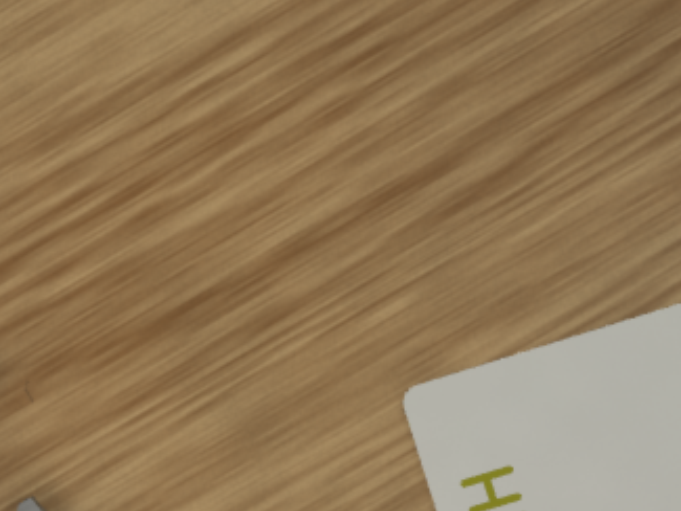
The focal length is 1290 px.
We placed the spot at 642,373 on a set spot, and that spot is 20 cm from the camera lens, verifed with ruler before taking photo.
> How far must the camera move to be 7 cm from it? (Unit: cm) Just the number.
13
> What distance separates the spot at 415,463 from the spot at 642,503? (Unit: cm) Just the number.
3
